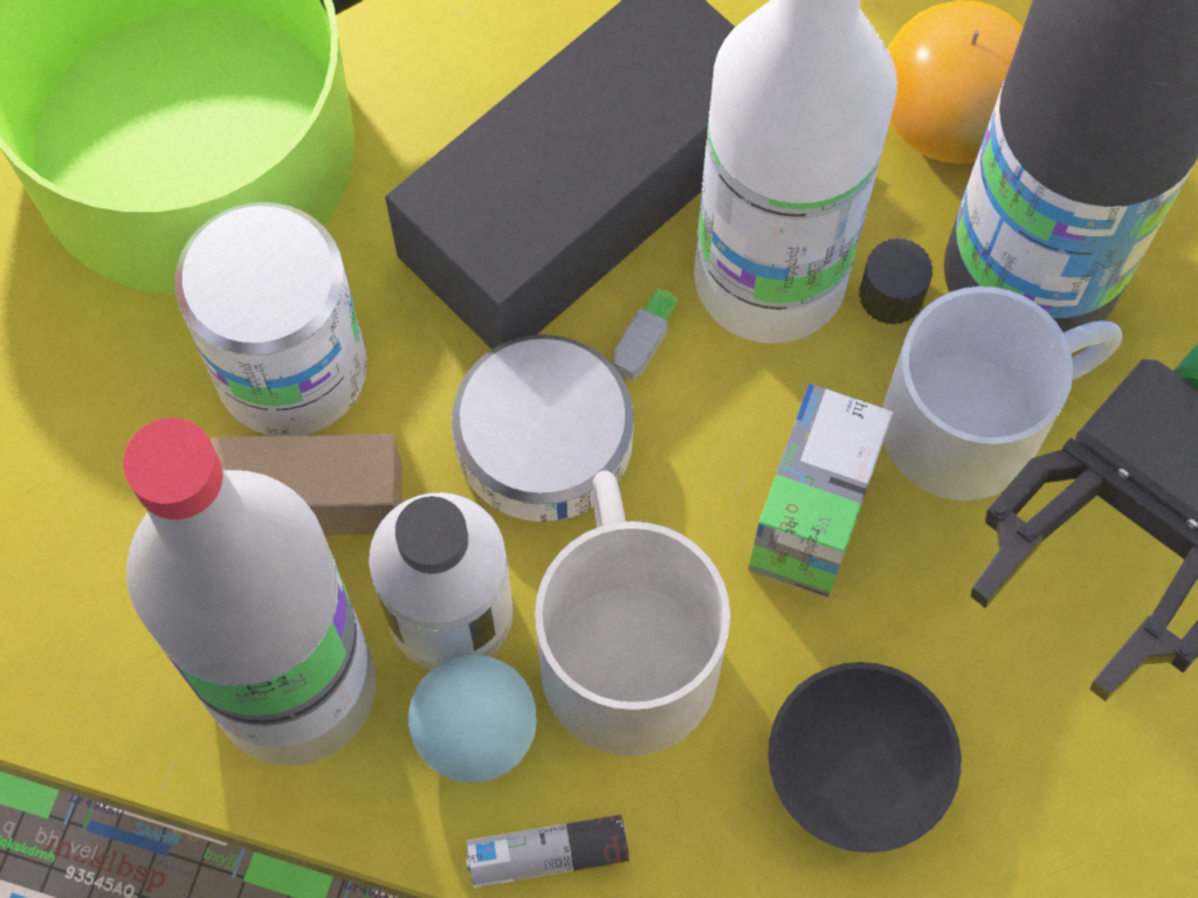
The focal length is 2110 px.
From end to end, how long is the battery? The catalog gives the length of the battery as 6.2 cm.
You said it's 6.2 cm.
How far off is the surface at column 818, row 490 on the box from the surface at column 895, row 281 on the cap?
Straight line: 11.9 cm.
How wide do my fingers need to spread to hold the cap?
2.7 cm
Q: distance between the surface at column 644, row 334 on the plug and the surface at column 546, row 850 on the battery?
I get 22.2 cm.
